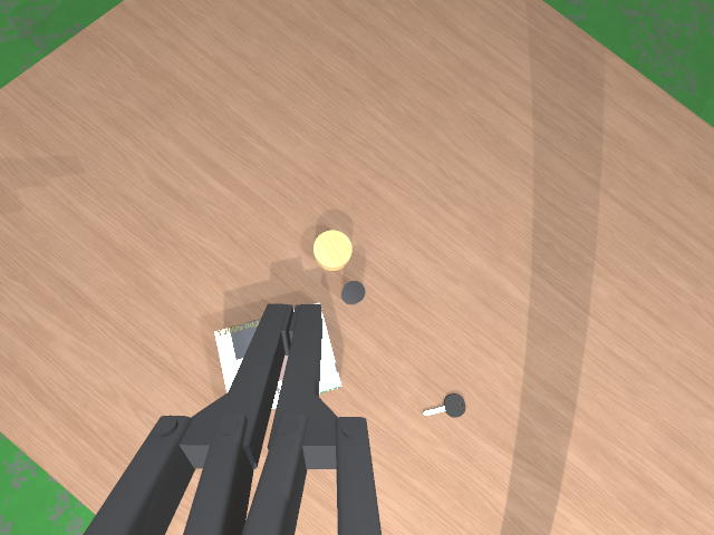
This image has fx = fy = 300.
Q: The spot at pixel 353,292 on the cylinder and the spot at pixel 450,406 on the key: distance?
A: 18.9cm
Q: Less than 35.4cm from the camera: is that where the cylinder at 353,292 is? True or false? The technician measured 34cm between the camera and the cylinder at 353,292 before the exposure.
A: True
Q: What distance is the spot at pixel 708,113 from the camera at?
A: 140.6cm
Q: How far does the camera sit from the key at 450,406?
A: 35.6cm
